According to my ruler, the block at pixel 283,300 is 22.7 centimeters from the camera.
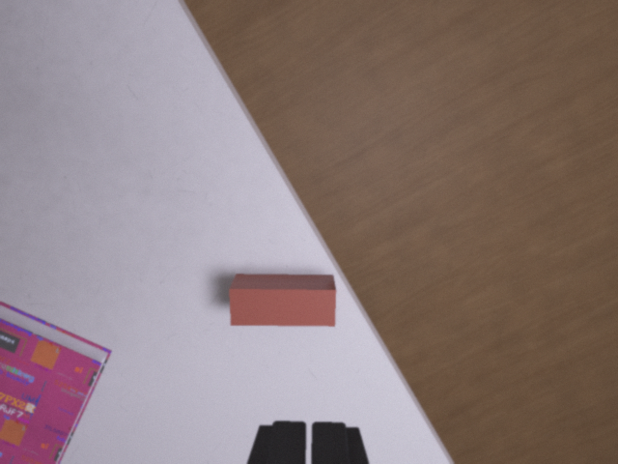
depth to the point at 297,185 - 95 centimeters.
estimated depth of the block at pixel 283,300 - 22.7 centimeters.
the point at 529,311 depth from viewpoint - 102.3 centimeters.
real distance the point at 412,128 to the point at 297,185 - 25.5 centimeters.
